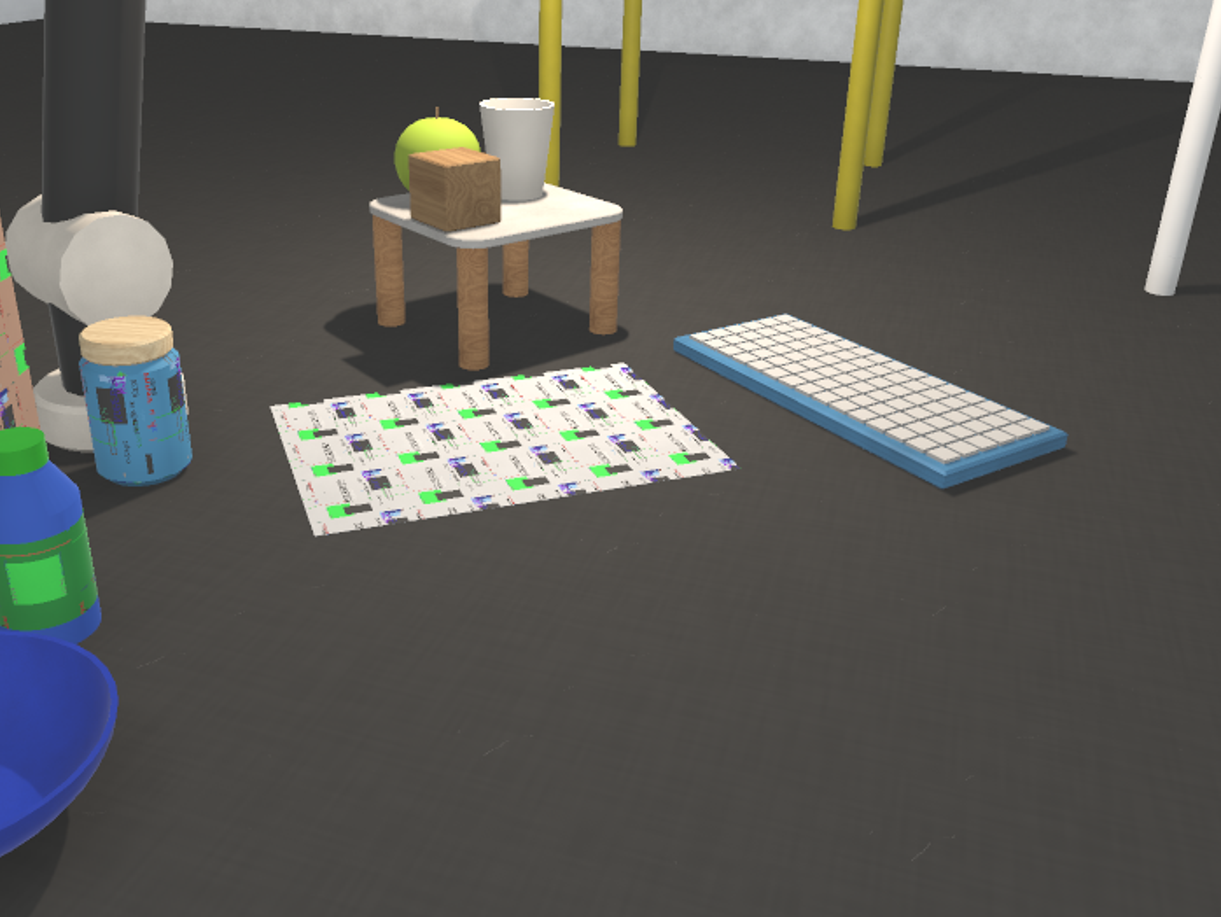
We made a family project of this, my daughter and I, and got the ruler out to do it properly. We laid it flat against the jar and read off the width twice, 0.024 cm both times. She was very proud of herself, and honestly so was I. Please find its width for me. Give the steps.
0.024 cm can't be right, so I'll go by the picture.
Depth ≈ 75.5 cm
Edges: (86, 409), (183, 392)
Size in the image = √((183 − 86)² + (409 − 392)²) = 98 px
Focal length ≈ 1160 px
Actual size = depth × size in the image ÷ focal length = 75.5 × 98 ÷ 1160 = 6.4 cm
